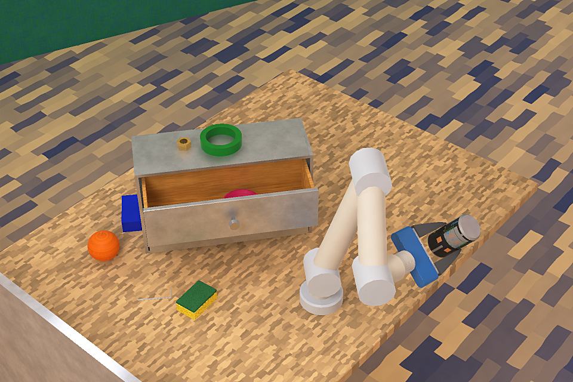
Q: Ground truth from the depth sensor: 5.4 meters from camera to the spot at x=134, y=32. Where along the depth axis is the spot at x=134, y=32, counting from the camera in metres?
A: 5.4 meters.
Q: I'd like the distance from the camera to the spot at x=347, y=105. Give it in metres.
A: Around 3.31 meters.
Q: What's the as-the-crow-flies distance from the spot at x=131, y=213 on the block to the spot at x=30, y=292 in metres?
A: Around 0.39 meters.
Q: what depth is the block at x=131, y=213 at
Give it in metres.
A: Around 2.8 meters.
